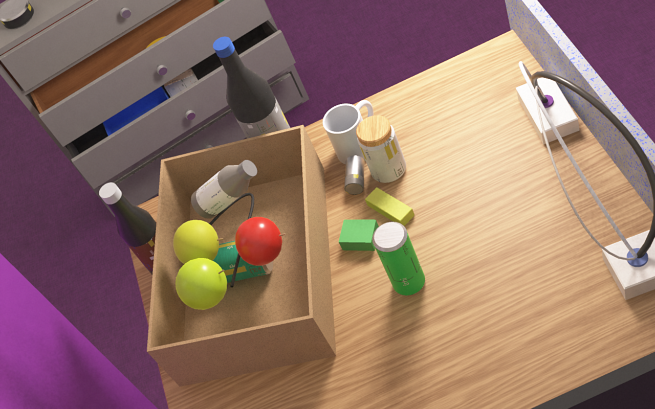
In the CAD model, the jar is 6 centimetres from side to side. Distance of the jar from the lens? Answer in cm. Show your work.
Real size ≈ 6.0 cm (from the question)
Endpoints: (363, 155), (398, 142)
Size in the image = √((398 - 363)² + (155 - 142)²) = 37 px
Focal length ≈ 950 px
Depth = focal length × real size / size in the image = 950 × 6.0 / 37 = 154.1 cm
